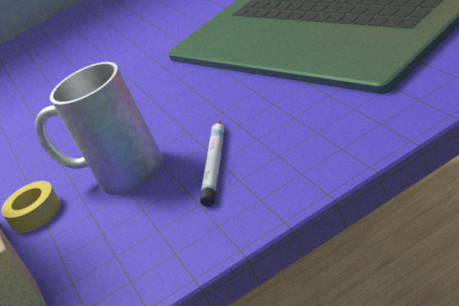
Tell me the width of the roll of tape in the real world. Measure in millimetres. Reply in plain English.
Around 51 millimetres, I'd say.
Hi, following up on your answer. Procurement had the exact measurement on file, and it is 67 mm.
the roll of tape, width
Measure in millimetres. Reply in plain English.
67 millimetres
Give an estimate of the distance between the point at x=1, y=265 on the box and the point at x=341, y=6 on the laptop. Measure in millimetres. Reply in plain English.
604 millimetres
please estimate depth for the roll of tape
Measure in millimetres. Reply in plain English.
That's 916 millimetres.
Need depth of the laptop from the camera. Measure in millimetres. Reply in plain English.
1077 millimetres.
